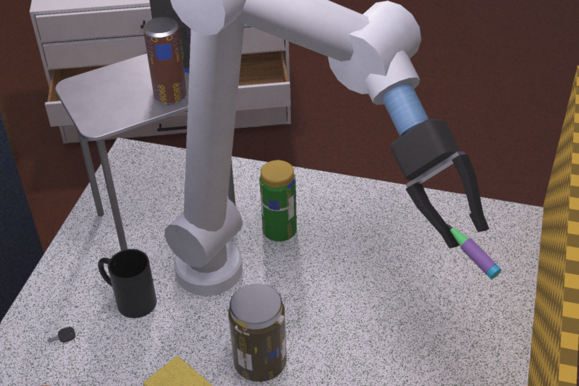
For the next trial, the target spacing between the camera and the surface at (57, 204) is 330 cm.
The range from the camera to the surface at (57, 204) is 289.9 cm.
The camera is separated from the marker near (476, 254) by 111 cm.
